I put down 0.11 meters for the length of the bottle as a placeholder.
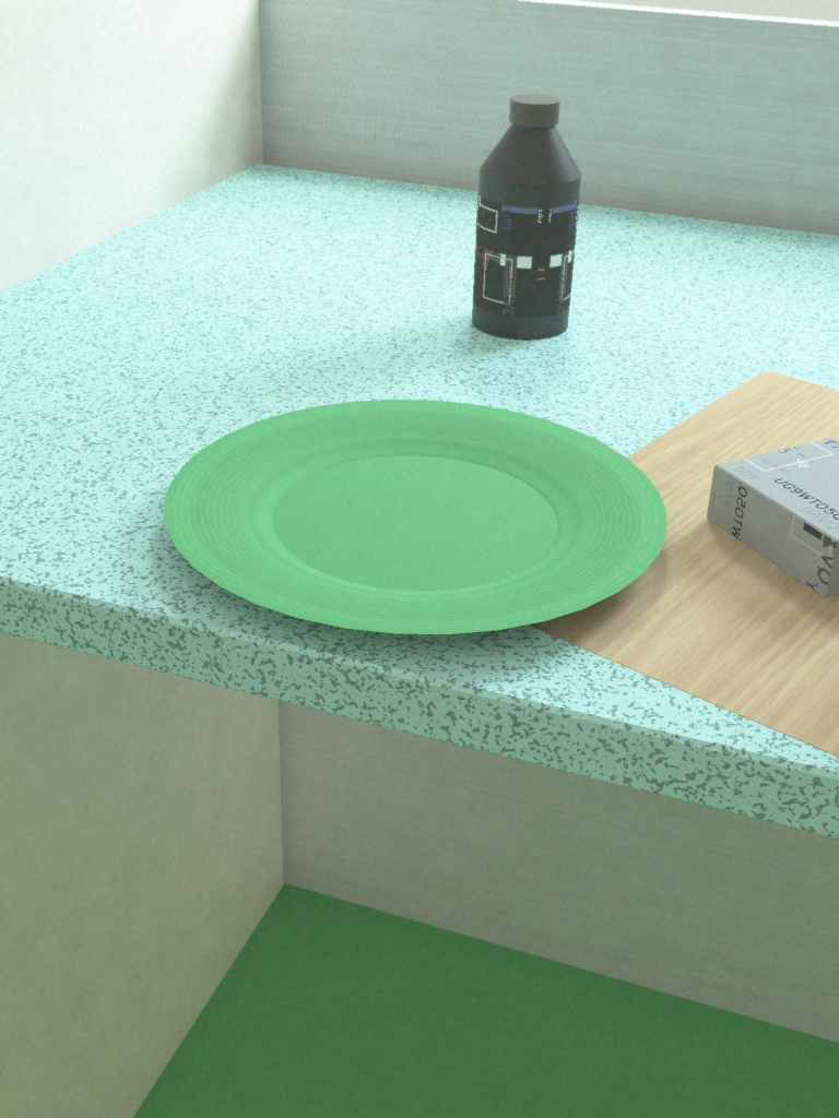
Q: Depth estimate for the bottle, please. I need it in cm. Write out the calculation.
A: Real size ≈ 14.7 cm
Edge pixels: (519, 340), (535, 93)
Size in pixels = √((535 - 519)² + (340 - 93)²) = 248 px
Focal length ≈ 1360 px
Distance from the camera = focal length × real size / size in pixels = 1360 × 14.7 / 248 = 80.6 cm
